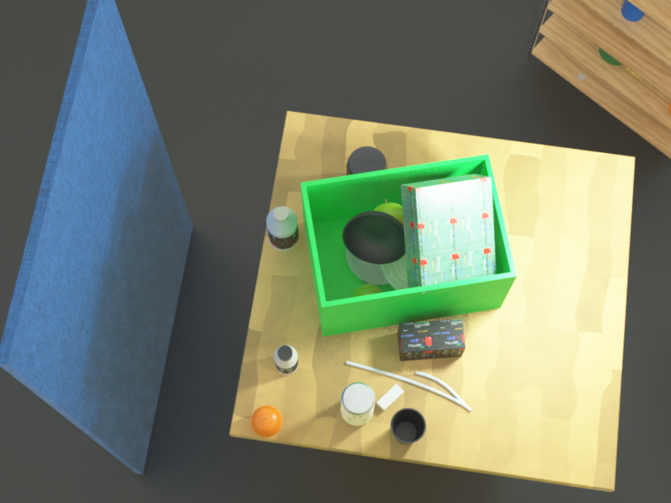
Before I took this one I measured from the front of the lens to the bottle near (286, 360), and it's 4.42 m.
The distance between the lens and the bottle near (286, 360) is 4.42 m.
